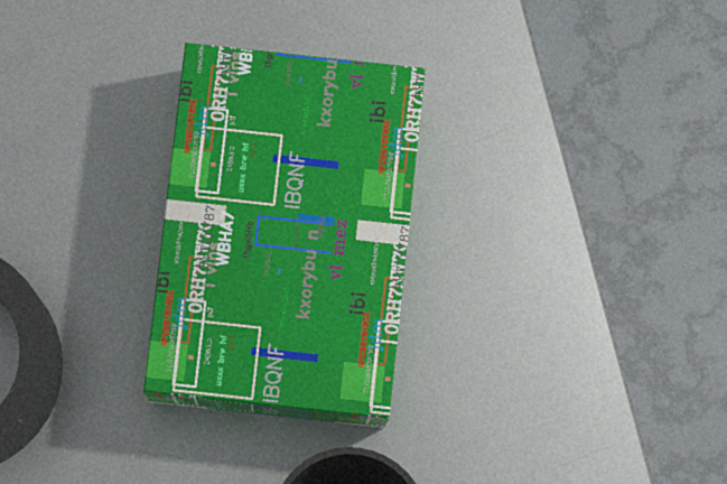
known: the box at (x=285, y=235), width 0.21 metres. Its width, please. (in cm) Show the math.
Real size = 21.0 cm (given)
No estimate is needed, so the answer is 21.0 cm.
